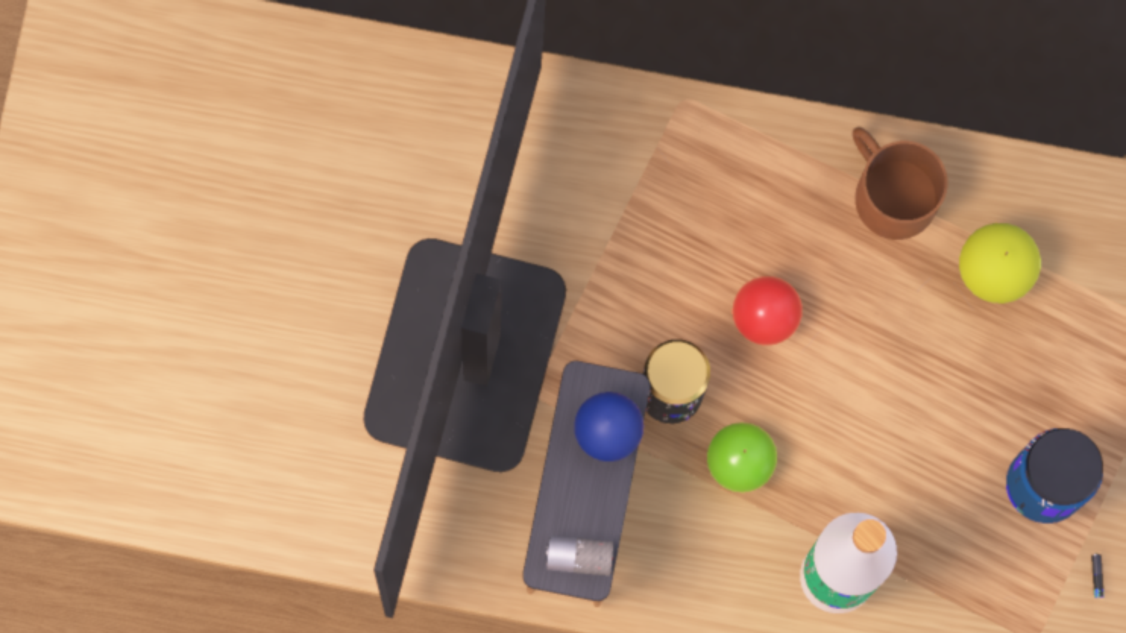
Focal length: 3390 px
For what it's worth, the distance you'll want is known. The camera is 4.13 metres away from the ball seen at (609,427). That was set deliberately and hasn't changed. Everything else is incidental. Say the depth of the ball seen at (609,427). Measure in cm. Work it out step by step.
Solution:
Depth ≈ 413.0 cm (from the question)
There's nothing to calculate: the depth is 413.0 cm.
